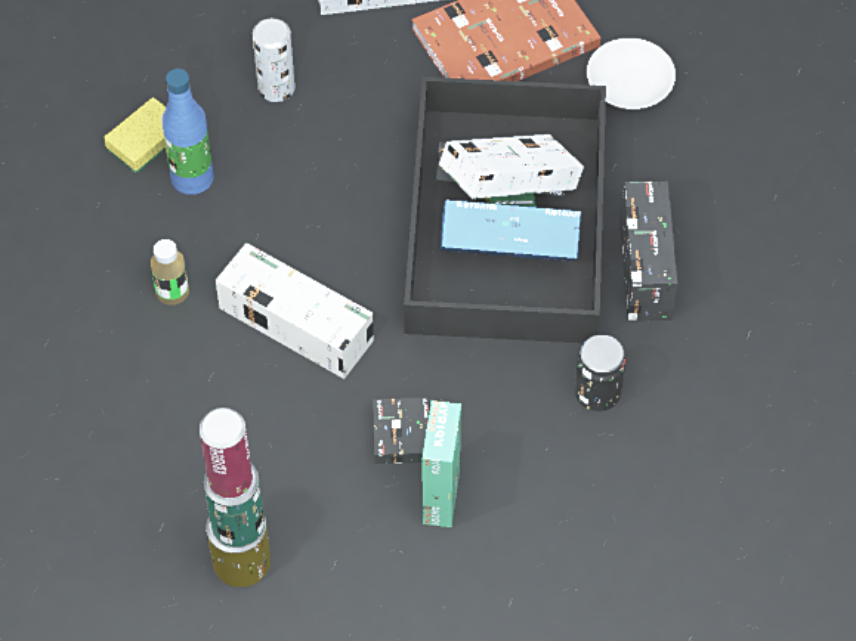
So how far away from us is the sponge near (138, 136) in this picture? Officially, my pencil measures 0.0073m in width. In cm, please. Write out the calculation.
Physical size ≈ 8.0 cm
Edges: (117, 157), (160, 122)
Size in pixels = √((160 - 117)² + (157 - 122)²) = 55 px
Focal length ≈ 2360 px
Distance from the camera = focal length · physical size / size in pixels = 2360 · 8.0 / 55 = 343.3 cm
